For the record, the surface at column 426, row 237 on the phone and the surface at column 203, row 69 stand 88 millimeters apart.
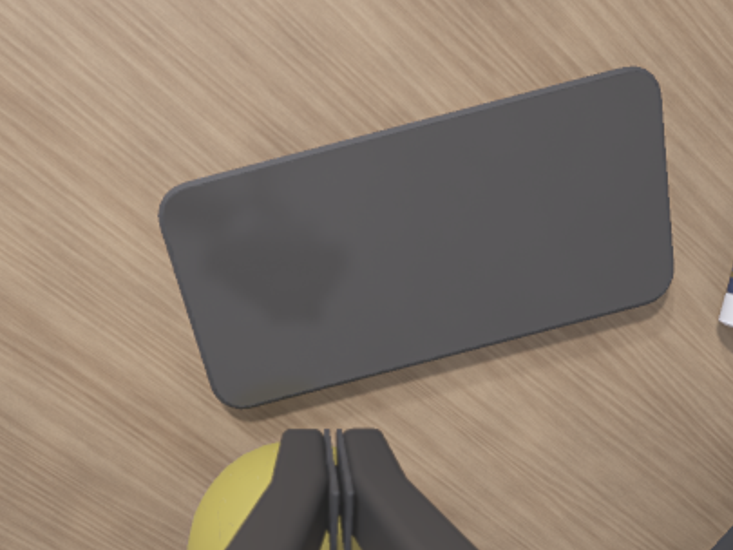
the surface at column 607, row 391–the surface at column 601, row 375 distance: 7 millimeters.
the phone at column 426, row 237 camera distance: 202 millimeters.
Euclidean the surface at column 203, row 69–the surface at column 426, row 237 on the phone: 88 millimeters.
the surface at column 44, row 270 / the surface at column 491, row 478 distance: 180 millimeters.
